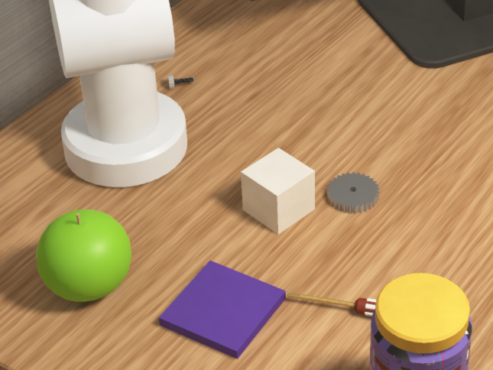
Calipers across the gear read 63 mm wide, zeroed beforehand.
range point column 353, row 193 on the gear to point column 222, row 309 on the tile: 242 mm.
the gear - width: 63 mm.
